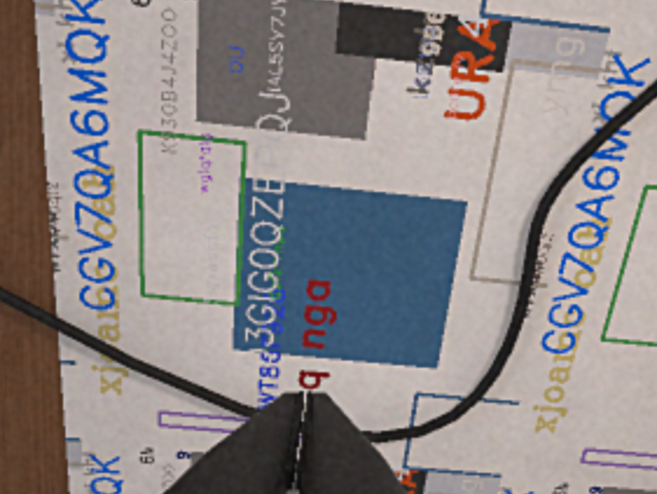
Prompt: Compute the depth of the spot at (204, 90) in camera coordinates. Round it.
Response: Around 8 in.

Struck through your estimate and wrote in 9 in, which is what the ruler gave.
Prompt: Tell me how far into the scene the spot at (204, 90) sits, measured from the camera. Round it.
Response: That's 9 in.

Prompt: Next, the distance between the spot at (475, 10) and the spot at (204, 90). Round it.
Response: I get 4 in.

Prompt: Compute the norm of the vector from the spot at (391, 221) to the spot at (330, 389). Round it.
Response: Straight line: 3 in.

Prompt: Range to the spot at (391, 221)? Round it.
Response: 9 in from the camera.

